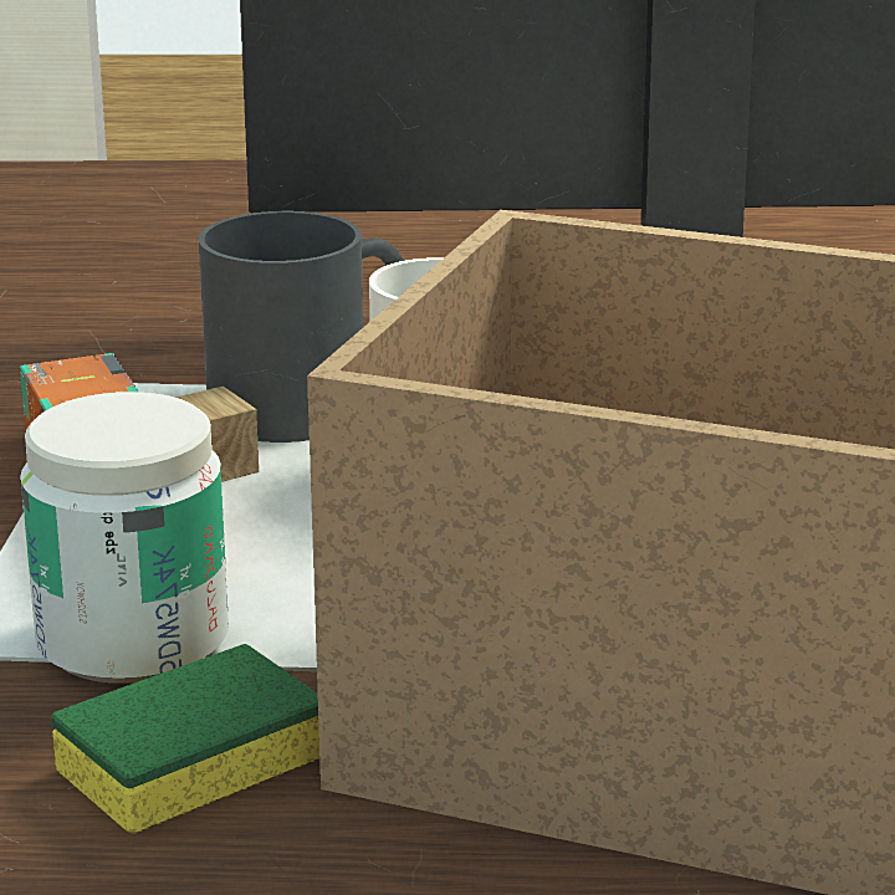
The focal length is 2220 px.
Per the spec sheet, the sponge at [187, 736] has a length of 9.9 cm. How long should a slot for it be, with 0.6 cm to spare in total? It works out to 10.5 cm.
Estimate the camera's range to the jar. The camera is 88.7 cm from the jar.
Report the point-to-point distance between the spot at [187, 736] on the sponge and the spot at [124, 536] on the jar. I get 9.5 cm.
